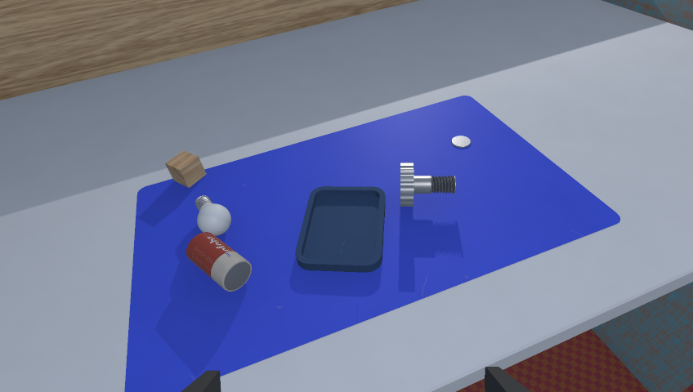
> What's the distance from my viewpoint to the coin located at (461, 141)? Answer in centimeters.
50.6
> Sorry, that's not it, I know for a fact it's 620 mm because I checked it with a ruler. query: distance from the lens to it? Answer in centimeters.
62
